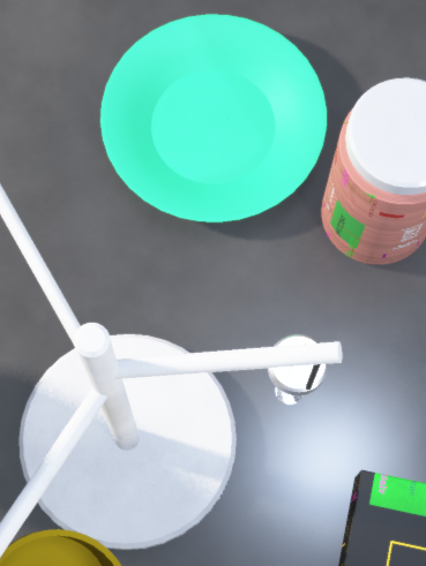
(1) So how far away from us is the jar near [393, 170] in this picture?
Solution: 26.3 inches
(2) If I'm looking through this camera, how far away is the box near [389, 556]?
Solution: 27.6 inches
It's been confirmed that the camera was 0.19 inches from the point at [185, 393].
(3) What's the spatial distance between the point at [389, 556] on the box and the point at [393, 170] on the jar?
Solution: 8.9 inches
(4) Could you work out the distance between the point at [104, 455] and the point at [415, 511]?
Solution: 7.6 inches
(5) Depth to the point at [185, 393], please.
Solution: I think there's been a mix-up: it looks like 29.6 inches, not 0.19 inches.
